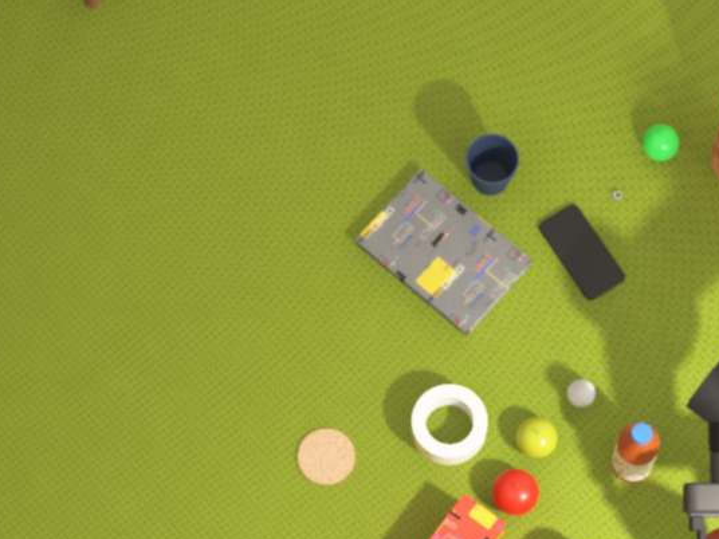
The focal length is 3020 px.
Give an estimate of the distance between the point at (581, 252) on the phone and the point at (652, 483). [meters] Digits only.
0.38
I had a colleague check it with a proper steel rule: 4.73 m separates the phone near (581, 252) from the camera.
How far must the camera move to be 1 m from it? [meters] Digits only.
3.73
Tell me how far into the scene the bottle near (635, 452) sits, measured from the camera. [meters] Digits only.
4.49
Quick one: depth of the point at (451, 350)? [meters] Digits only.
4.69
